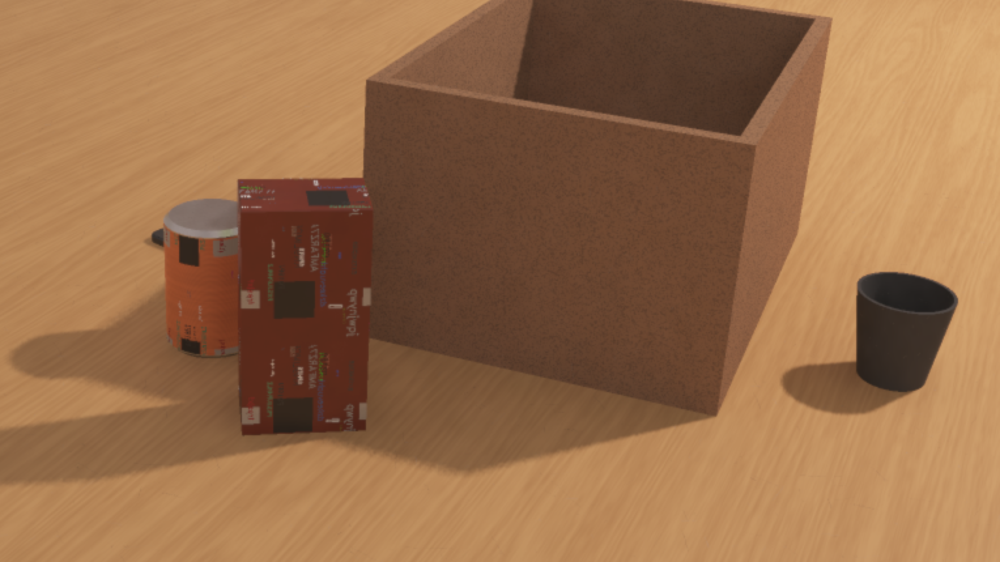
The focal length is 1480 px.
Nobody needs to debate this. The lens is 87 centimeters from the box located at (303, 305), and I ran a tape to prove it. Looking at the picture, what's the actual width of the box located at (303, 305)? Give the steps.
Distance from the camera ≈ 87.0 cm (given)
Opposite edges: (238, 306), (369, 306)
Apparent span = 369 - 238 = 131 px
True span = distance from the camera * apparent span / focal length = 87.0 * 131 / 1480 = 7.7 cm
